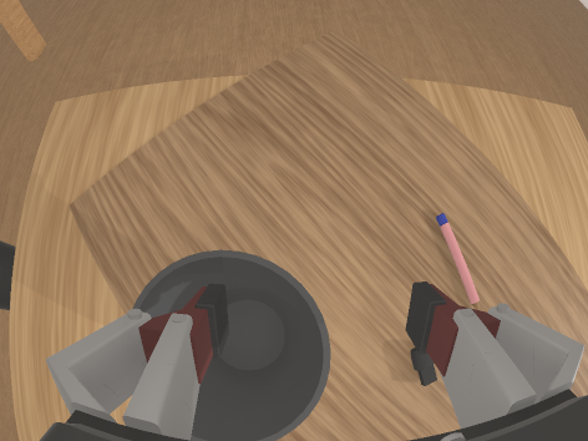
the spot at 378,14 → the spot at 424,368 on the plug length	1786 millimetres
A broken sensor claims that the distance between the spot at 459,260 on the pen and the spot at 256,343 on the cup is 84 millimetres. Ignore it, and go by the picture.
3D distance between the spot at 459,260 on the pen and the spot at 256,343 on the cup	182 millimetres
